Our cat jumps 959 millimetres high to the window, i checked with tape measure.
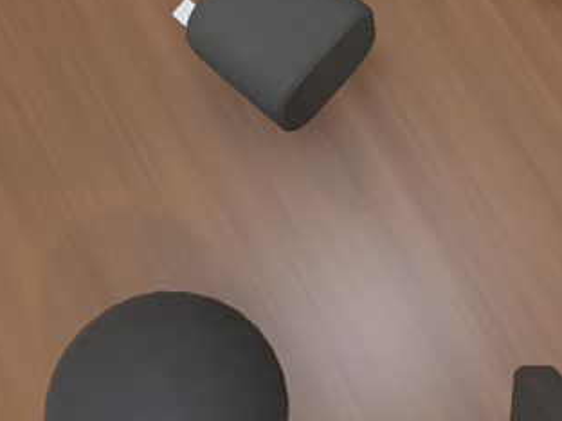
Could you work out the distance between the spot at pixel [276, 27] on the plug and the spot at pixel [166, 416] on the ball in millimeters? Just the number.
94

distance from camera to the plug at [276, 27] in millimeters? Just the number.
193

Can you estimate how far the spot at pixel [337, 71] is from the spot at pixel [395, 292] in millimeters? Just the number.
61

